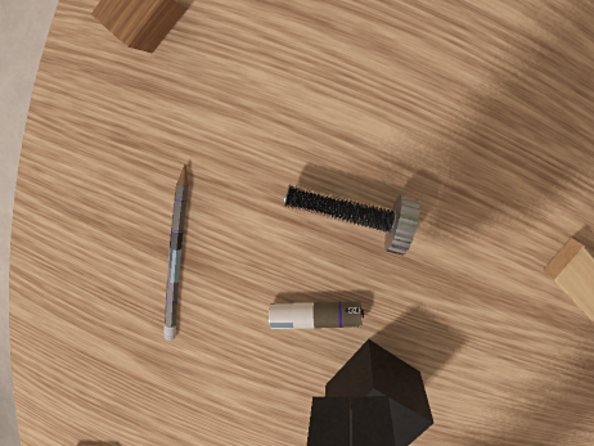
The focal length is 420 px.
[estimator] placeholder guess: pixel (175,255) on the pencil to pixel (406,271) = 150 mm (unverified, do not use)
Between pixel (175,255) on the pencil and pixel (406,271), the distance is 128 mm.
